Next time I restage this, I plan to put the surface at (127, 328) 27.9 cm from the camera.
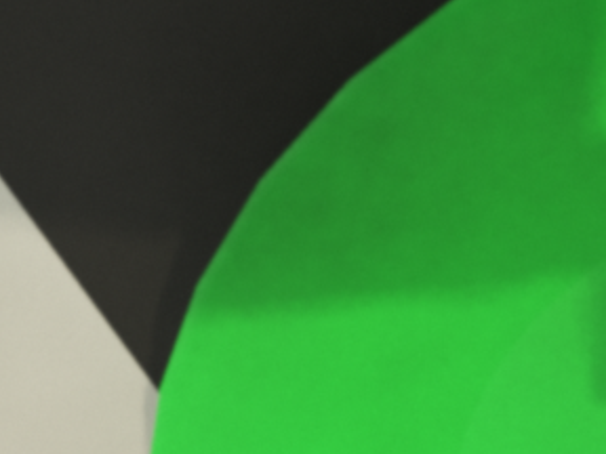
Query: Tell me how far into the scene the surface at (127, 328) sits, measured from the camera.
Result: 17.6 cm
